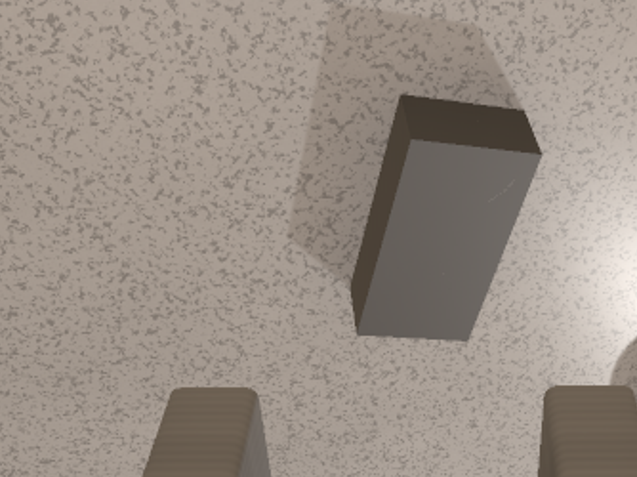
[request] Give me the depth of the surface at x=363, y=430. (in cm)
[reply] around 31.3 centimetres
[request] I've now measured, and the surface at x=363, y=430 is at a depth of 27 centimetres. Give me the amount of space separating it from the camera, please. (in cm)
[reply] 27 centimetres
